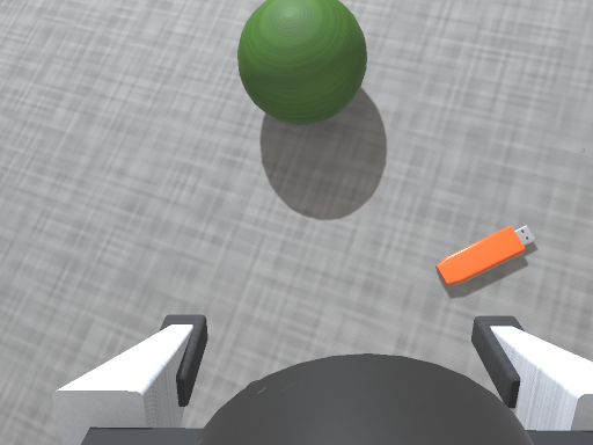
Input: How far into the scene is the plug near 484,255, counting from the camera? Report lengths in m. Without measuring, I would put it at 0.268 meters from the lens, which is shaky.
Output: 0.232 m.
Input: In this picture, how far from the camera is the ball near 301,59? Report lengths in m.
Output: 0.224 m.
